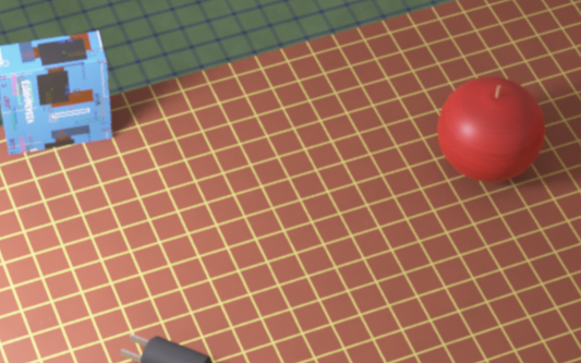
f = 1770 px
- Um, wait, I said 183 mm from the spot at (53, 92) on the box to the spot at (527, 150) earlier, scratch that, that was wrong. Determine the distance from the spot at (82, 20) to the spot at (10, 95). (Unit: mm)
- 1348 mm
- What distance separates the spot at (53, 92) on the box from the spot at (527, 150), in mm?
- 324 mm
